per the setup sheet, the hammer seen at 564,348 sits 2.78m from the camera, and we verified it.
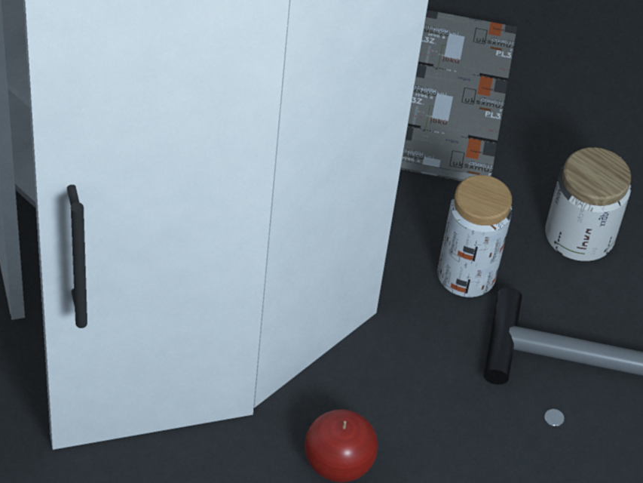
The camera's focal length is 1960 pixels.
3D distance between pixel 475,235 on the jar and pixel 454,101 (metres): 0.39
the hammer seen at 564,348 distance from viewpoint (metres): 2.78
